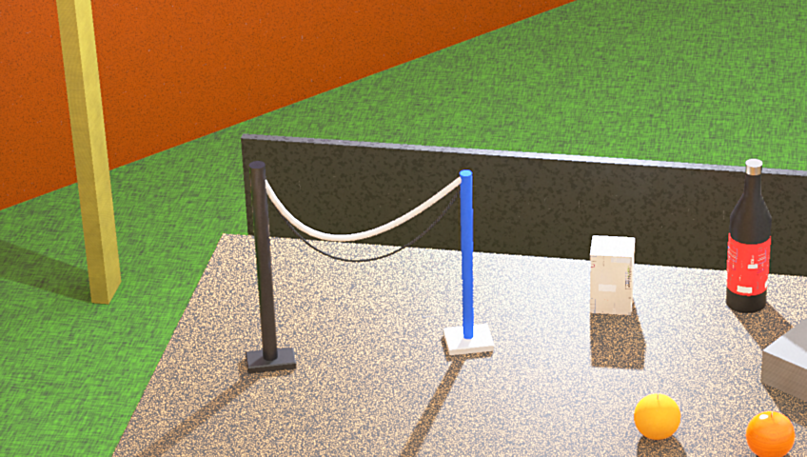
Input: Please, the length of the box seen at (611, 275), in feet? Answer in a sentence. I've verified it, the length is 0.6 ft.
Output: The overall length of the box seen at (611, 275) works out to 0.6 ft.
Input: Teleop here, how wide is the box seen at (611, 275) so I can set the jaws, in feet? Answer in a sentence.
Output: The width across the box seen at (611, 275) works out to 0.3 ft.
